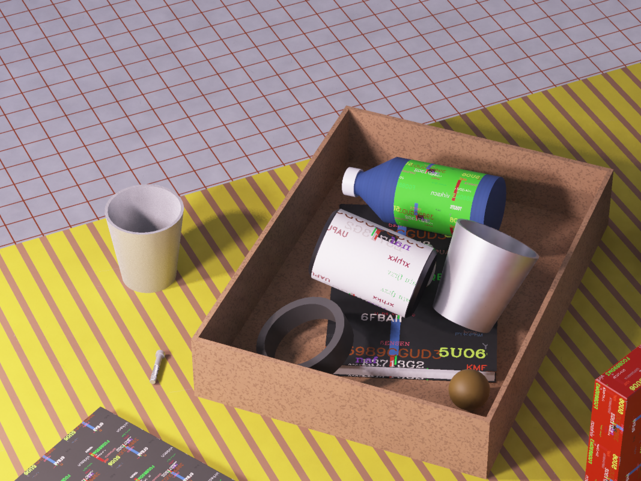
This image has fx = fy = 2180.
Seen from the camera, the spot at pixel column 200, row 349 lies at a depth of 2.08 m.
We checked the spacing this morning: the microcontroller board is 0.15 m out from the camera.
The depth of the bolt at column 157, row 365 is 2.15 m.
